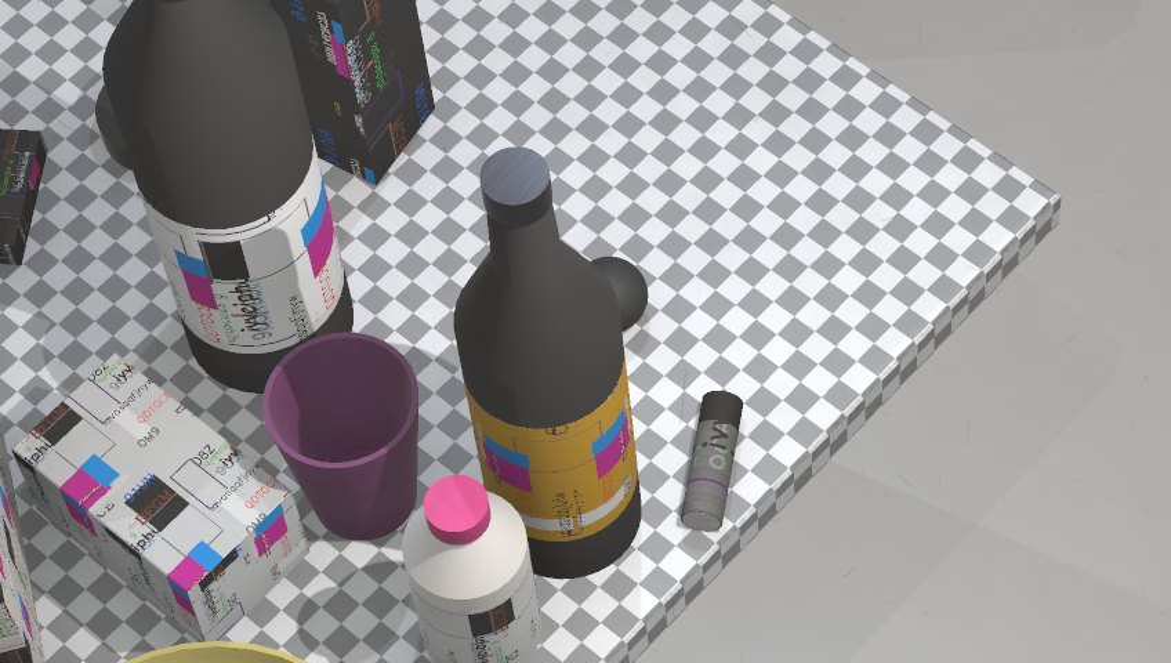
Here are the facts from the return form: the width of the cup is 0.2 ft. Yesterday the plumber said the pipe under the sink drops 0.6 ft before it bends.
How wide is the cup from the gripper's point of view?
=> 0.2 ft.
